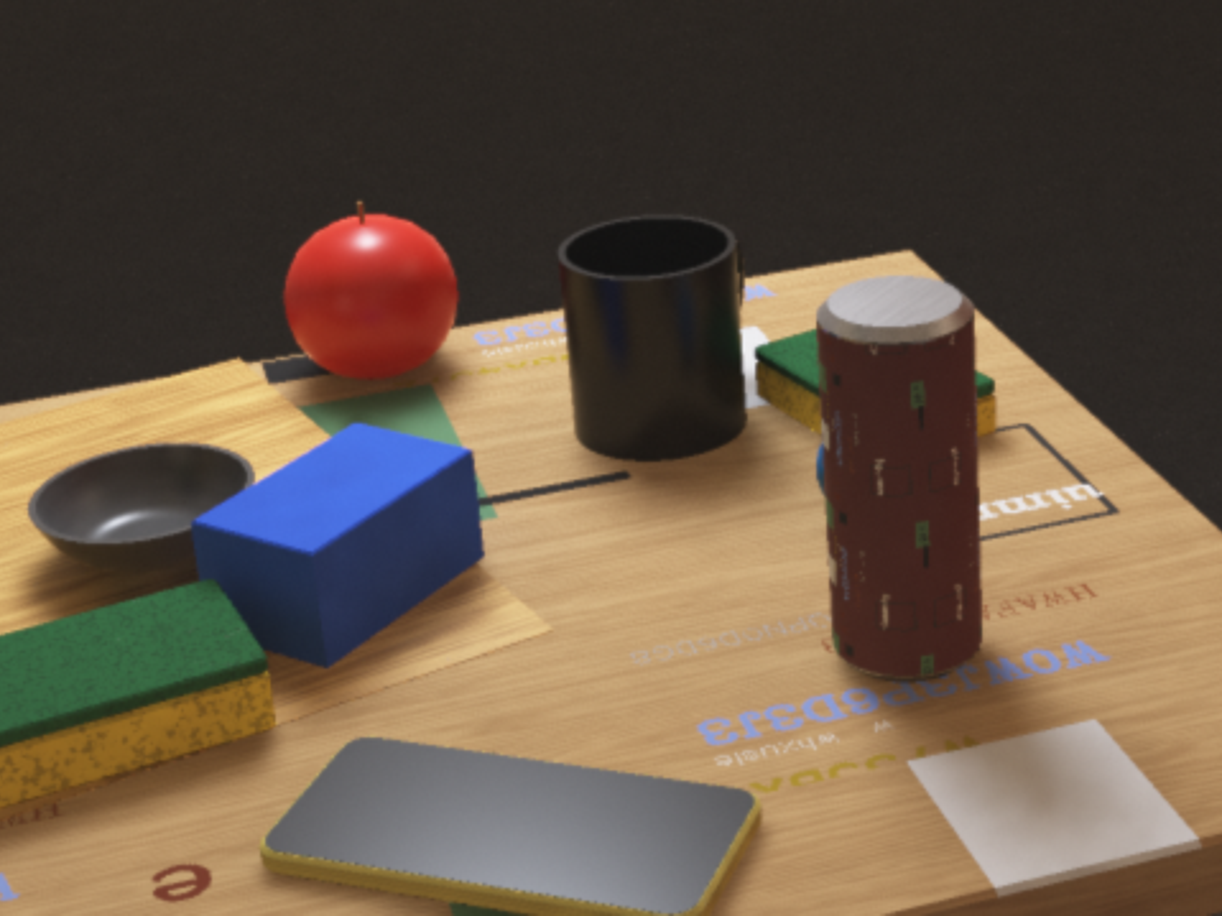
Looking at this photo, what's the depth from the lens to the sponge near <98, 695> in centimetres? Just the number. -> 83.3
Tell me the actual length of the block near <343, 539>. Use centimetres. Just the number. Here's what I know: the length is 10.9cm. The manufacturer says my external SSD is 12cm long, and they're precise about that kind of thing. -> 10.9
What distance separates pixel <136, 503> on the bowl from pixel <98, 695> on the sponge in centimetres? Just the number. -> 19.9
